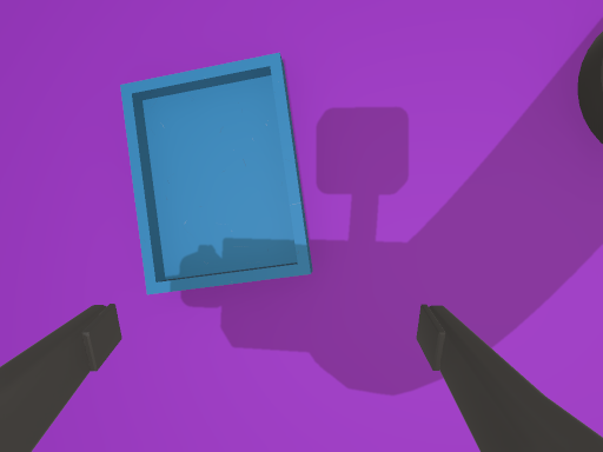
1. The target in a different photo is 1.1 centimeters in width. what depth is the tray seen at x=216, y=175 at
around 20.8 centimeters
